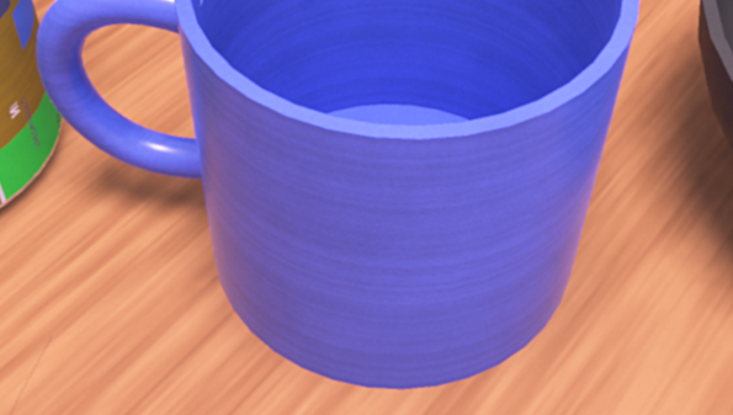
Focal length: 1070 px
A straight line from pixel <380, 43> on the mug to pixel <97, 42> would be 9cm long.
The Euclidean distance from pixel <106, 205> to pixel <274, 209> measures 8.4cm.
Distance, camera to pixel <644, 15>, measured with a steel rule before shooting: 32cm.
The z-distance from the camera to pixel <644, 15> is 32cm.
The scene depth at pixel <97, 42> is 31cm.
